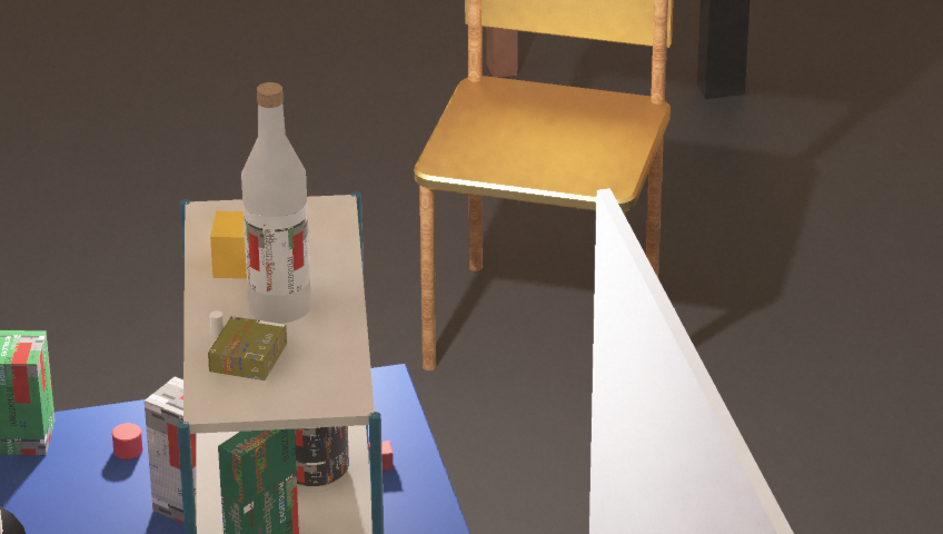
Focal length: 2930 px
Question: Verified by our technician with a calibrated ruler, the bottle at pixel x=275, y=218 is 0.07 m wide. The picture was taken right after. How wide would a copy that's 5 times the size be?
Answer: 0.35 m

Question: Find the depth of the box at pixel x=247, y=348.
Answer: 3.22 m

